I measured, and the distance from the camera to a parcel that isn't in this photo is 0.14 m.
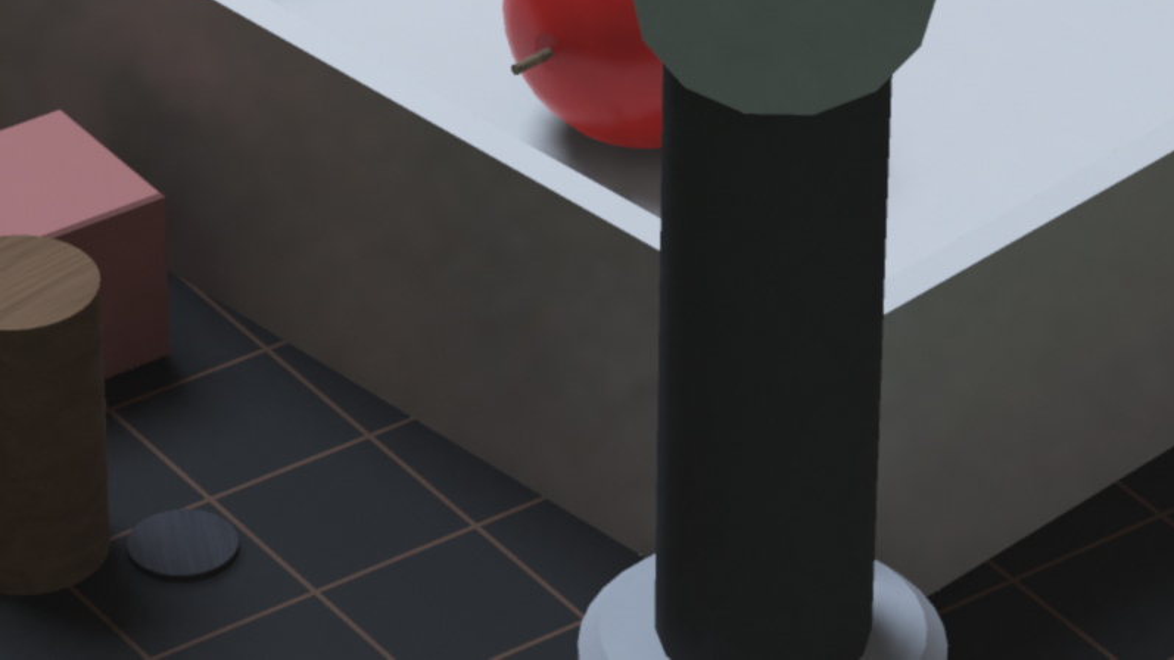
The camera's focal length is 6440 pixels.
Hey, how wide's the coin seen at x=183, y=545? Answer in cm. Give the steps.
Depth ~ 128.4 cm
Edge pixels: (127, 546), (239, 546)
Apparent size = 239 - 127 = 112 px
Actual size = depth * apparent size / focal length = 128.4 * 112 / 6440 = 2.2 cm
